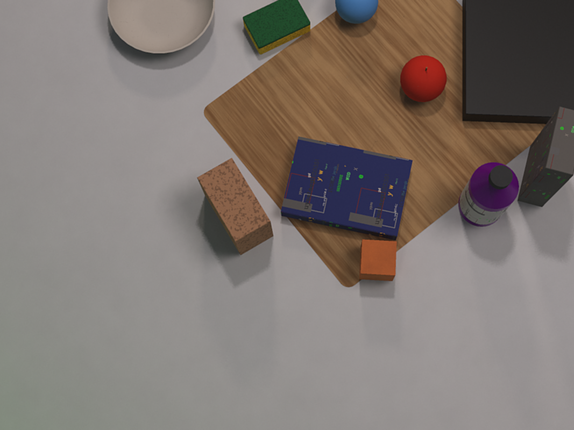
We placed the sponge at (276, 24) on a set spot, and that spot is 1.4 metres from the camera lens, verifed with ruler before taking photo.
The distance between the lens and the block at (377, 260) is 1.29 metres.
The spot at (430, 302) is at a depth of 1.32 metres.
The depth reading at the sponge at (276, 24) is 1.4 metres.
